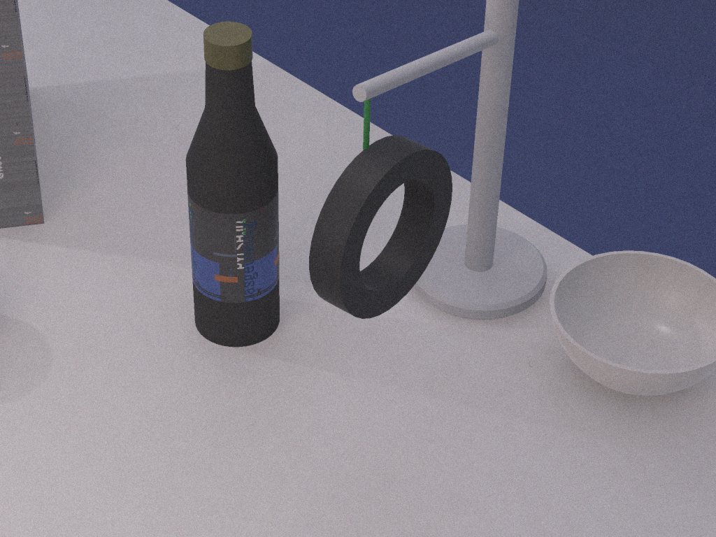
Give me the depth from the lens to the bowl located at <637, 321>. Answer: 43 inches
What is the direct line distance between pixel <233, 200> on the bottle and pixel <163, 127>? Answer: 12.2 inches
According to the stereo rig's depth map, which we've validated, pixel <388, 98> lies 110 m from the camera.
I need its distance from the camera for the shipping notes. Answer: Roughly 108.7 inches. The 110 m figure must have the wrong number or unit.
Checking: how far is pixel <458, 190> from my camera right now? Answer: 48.2 inches
